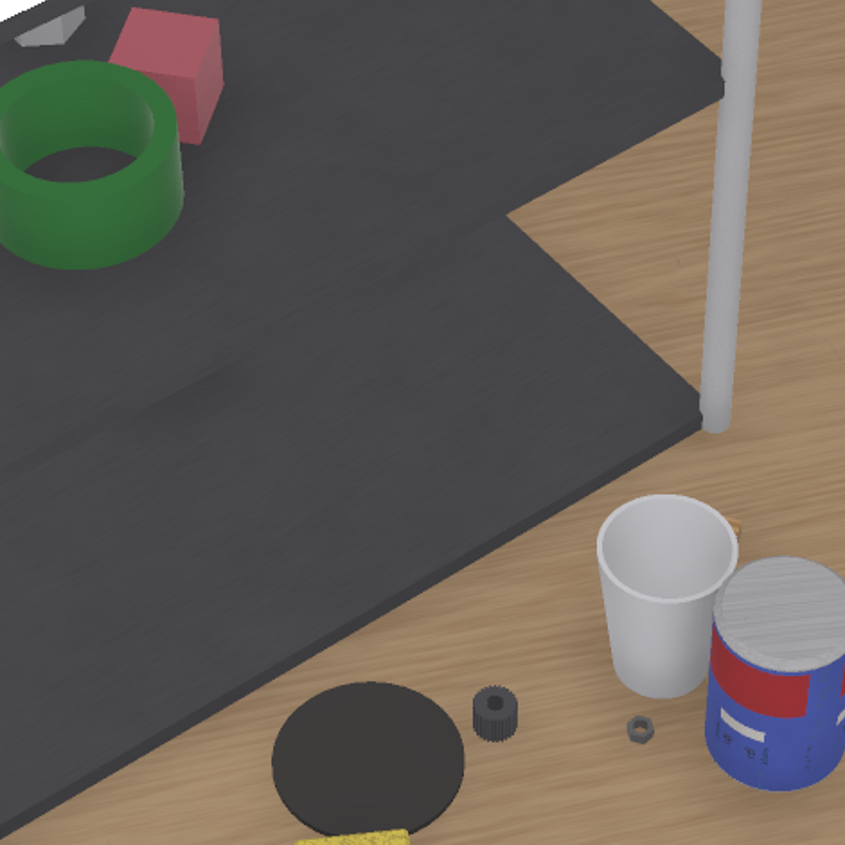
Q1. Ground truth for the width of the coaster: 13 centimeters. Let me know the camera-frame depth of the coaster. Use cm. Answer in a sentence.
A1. That's 228 centimeters.

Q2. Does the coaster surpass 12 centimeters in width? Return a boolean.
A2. true

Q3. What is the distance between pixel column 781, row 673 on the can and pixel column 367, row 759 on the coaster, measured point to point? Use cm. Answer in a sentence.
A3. It comes to 30 centimeters.

